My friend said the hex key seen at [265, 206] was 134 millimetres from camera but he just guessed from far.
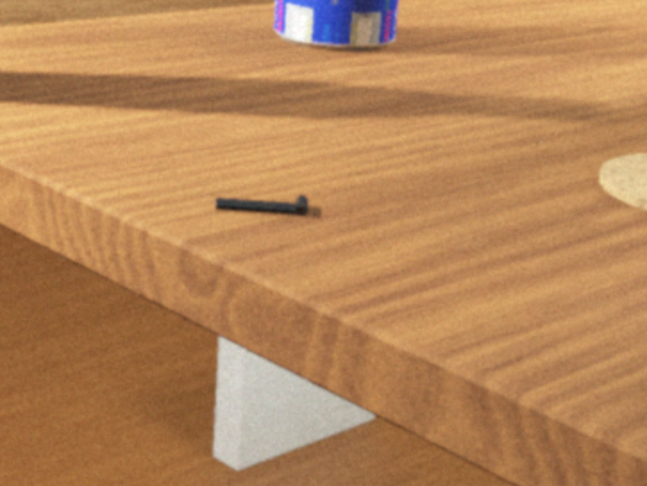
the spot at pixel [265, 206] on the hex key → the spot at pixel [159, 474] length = 1591 millimetres
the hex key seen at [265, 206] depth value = 574 millimetres
